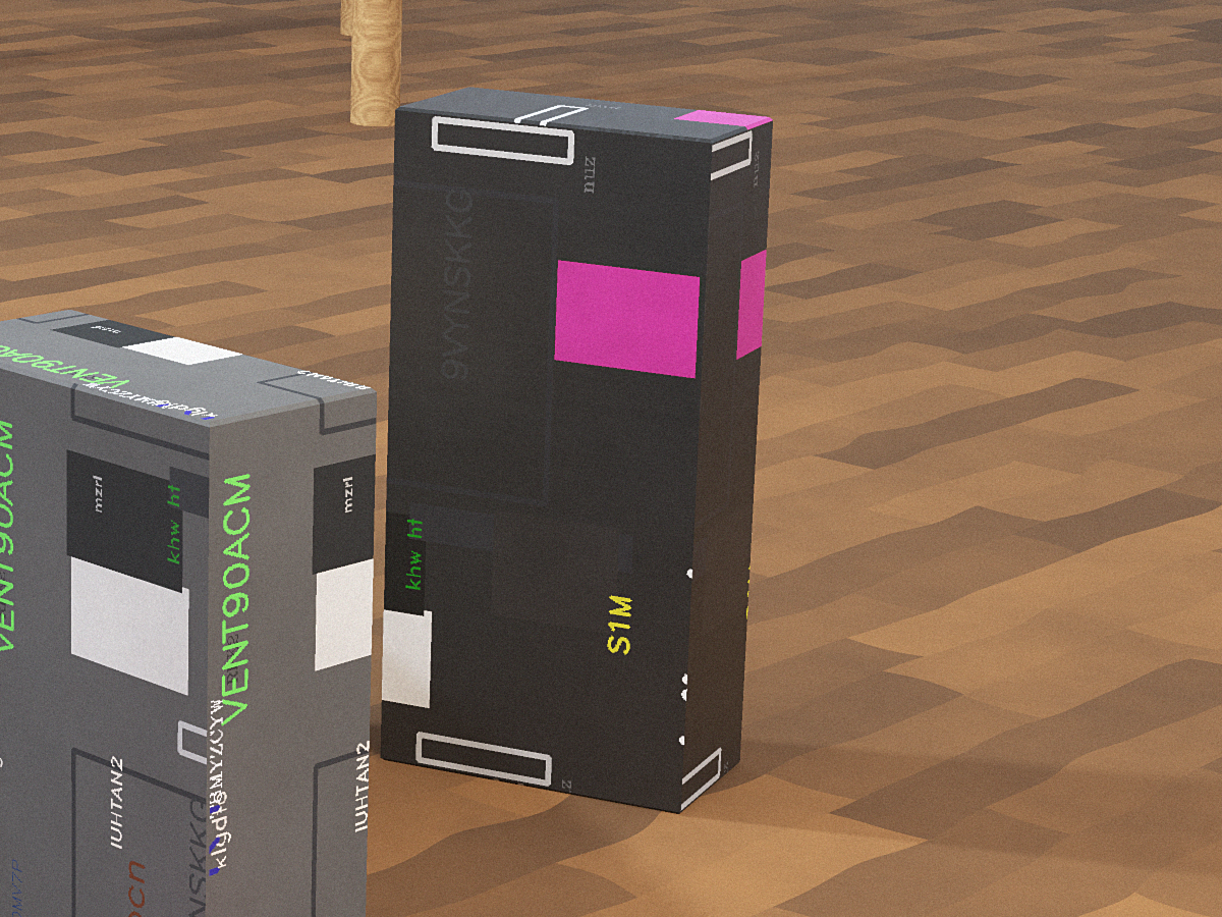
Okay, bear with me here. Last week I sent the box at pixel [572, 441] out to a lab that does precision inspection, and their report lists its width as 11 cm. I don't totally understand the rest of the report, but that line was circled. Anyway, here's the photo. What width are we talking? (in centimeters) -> 11 cm
